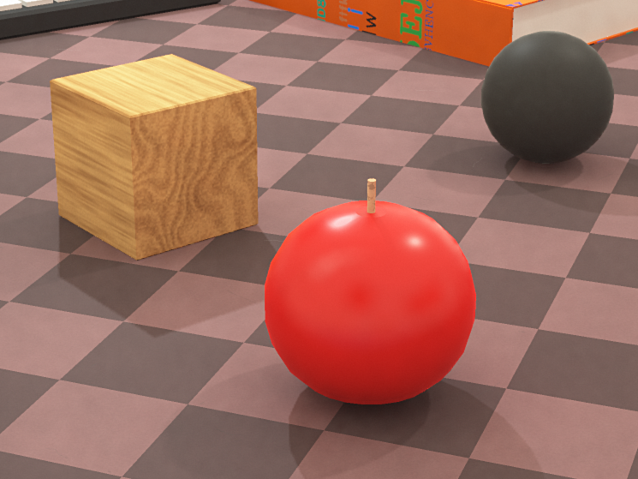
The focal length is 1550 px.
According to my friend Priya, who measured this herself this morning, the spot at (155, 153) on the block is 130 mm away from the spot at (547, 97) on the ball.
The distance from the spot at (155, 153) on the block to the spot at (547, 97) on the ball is 130 mm.
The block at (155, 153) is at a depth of 426 mm.
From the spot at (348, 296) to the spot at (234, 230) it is 124 mm.
